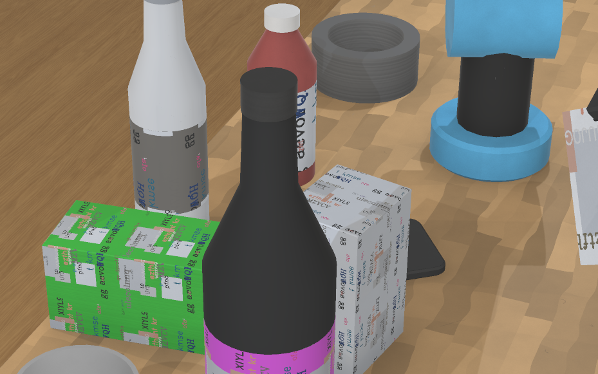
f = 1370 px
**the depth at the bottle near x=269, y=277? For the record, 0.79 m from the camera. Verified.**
0.79 m

